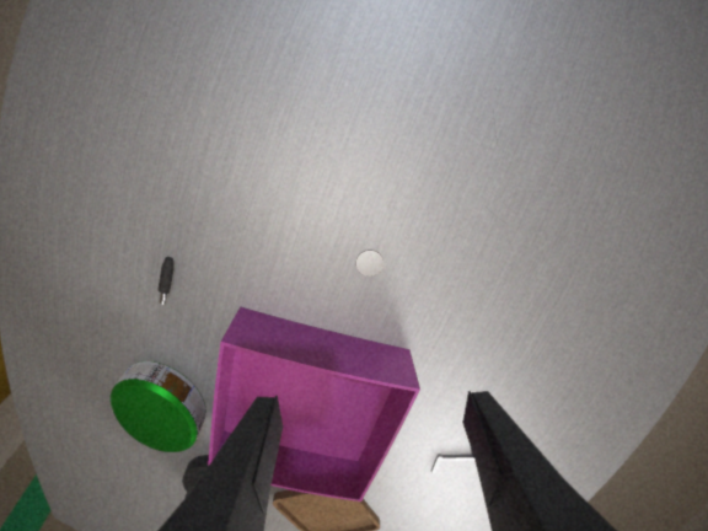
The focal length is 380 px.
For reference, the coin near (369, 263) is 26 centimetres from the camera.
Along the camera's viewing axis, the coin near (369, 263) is 26 centimetres out.
